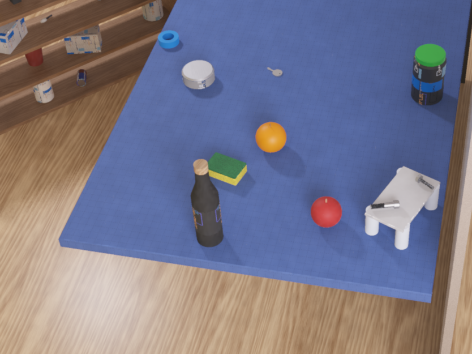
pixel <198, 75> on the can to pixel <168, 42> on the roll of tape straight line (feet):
0.6
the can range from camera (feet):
8.3
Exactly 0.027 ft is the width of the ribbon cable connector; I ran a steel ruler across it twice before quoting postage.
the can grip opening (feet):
0.3
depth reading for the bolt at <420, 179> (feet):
7.1
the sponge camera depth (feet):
7.5
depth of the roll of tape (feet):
8.7
